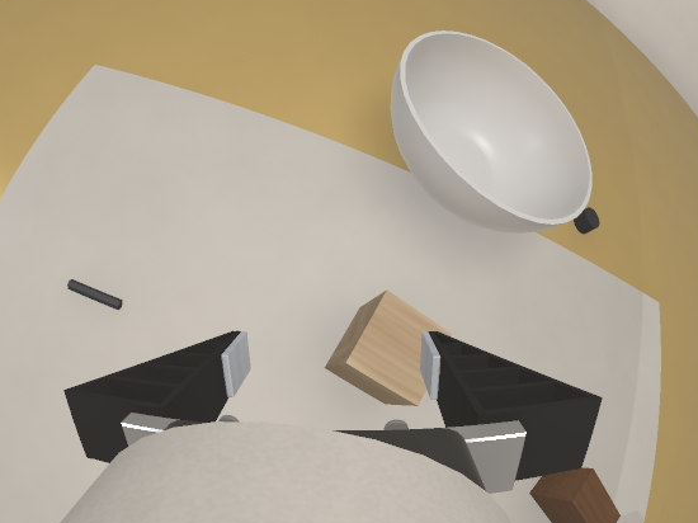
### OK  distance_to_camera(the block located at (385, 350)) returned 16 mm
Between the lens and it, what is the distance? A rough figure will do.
It looks closer to 16 centimeters, so I'd double-check that 16 mm.

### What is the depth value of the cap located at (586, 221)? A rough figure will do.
approximately 28 centimeters

